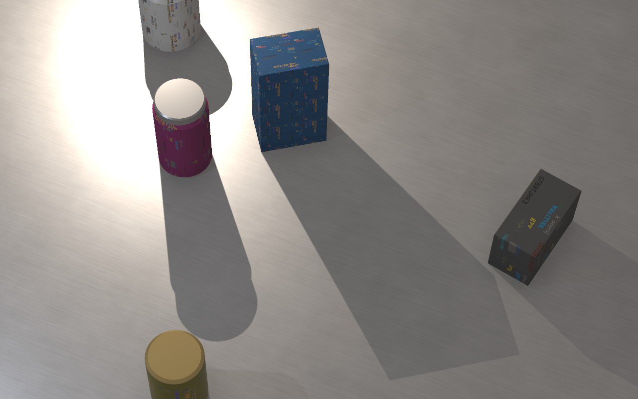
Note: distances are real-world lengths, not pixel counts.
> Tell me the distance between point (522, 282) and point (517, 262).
0.04 metres
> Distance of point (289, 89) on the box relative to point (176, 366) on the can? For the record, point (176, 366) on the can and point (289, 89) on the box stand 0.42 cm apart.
It looks closer to 0.42 metres, so I'd double-check that 0.42 cm.
